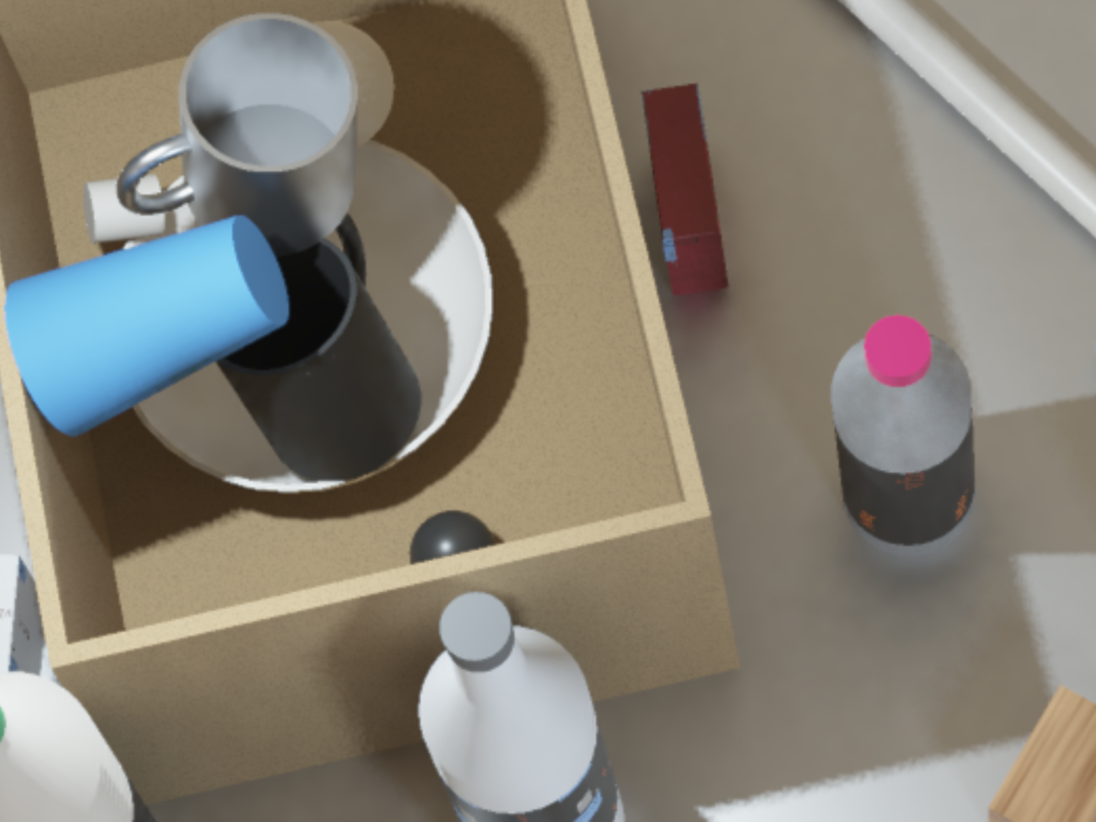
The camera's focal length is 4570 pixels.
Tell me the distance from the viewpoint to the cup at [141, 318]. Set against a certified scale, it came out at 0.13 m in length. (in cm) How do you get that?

True span = 13.0 cm (your figure)
Edges: (18, 368), (282, 280)
Span in pixels = sqrt((282 - 18)**2 + (368 - 280)**2) = 278 px
Depth = focal length * true span / span in pixels = 4570 * 13.0 / 278 = 213.7 cm
